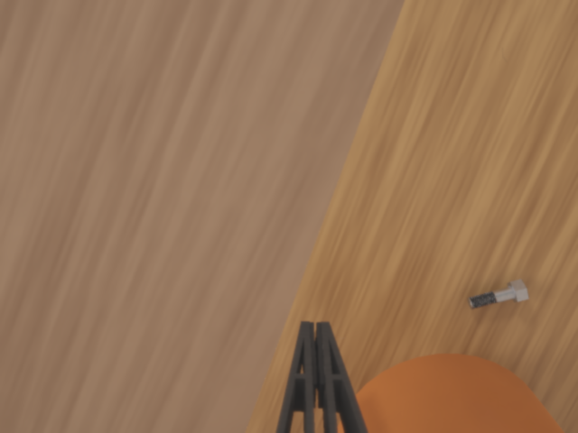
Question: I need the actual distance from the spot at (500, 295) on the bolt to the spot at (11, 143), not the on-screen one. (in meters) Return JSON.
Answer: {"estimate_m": 0.19}

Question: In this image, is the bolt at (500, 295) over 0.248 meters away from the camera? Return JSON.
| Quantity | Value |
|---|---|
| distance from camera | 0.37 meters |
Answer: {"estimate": true}

